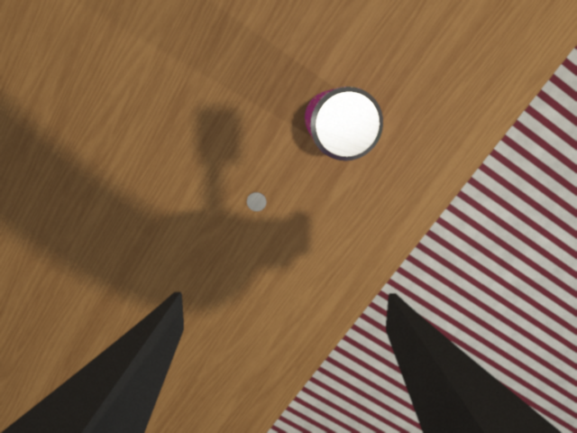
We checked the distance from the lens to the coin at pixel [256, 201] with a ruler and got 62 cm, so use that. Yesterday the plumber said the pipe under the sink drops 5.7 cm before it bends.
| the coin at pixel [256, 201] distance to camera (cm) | 62 |
